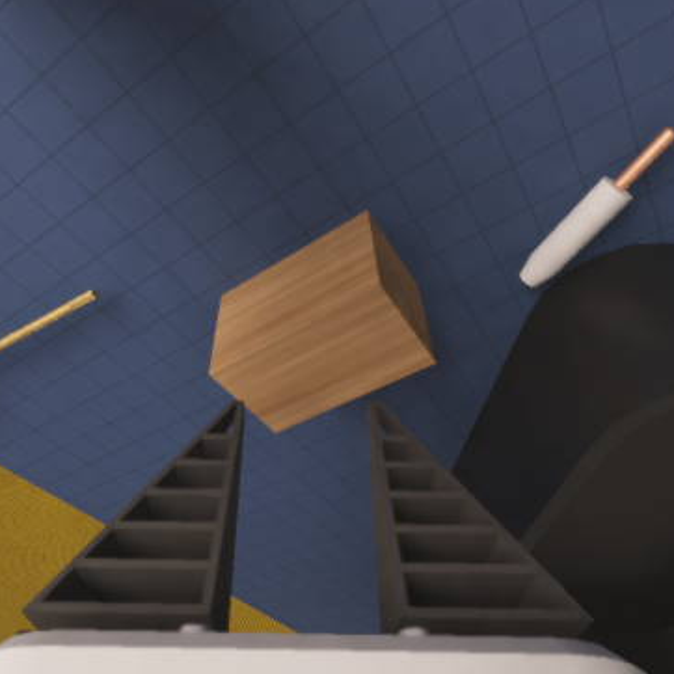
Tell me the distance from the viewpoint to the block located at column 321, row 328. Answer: 153 millimetres
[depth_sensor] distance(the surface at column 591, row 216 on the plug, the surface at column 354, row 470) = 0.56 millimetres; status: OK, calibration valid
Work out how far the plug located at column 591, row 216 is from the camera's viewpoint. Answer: 168 millimetres
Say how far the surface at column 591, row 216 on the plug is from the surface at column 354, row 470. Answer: I think there's been a mix-up: it looks like 149 millimetres, not 0.56 millimetres.
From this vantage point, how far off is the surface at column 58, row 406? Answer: 224 millimetres
